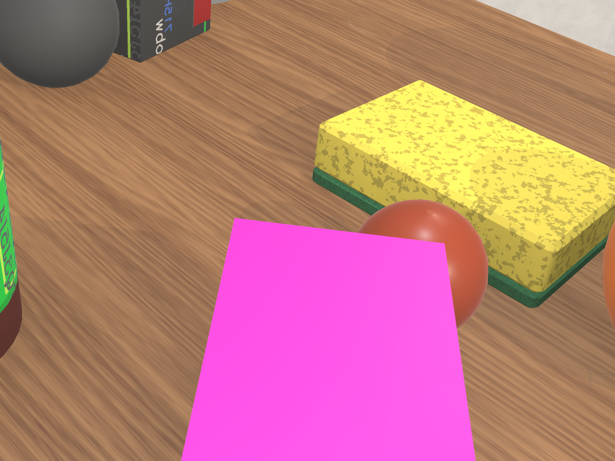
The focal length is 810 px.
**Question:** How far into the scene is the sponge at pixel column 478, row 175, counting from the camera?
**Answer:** 11.2 inches

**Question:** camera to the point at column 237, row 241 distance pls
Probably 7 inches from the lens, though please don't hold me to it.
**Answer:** 6.9 inches

